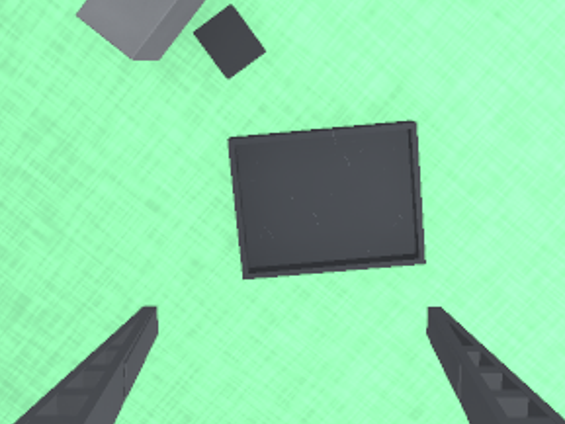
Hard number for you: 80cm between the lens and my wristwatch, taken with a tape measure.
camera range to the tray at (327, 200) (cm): 36
